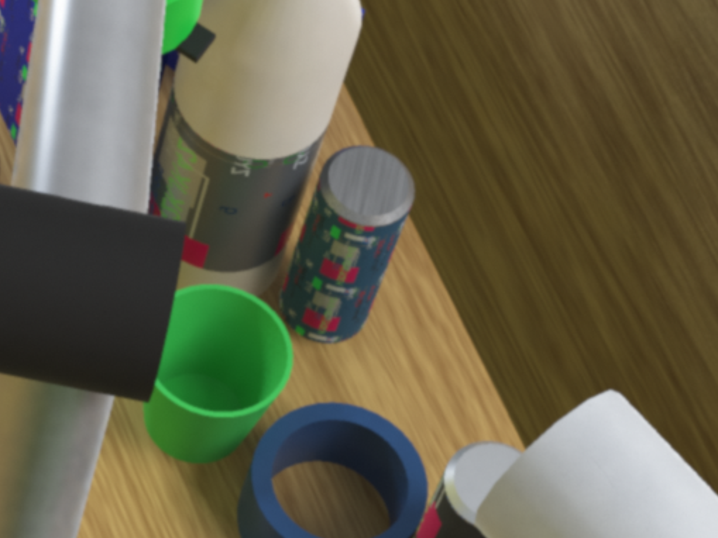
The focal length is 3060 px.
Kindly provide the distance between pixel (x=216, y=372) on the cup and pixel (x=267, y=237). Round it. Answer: Roughly 8 cm in a straight line.
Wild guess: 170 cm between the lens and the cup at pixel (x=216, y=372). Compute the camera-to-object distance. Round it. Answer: 173 cm, roughly.
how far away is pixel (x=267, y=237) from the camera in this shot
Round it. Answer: Its depth is about 172 cm.
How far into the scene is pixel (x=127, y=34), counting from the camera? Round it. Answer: It's roughly 104 cm from the lens.
